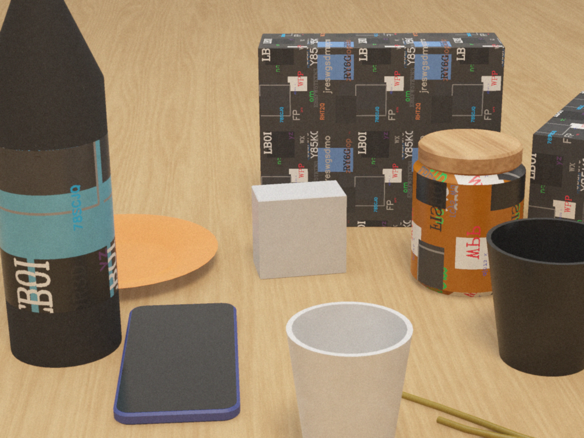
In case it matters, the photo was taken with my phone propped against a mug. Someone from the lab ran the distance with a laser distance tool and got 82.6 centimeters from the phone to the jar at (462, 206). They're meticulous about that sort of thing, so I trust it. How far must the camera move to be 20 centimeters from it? 62.6 centimeters.
